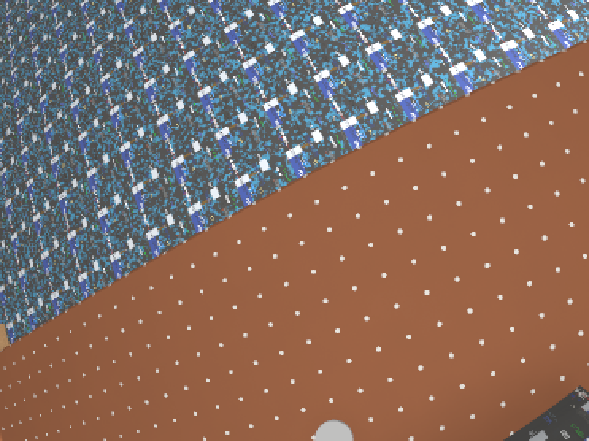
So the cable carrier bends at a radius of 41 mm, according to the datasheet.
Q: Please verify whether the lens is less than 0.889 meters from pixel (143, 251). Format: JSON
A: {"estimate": false}
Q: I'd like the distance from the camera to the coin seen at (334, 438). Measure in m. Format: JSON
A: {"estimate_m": 0.184}
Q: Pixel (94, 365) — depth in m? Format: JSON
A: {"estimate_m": 0.237}
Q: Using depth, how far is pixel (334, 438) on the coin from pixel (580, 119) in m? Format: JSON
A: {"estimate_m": 0.188}
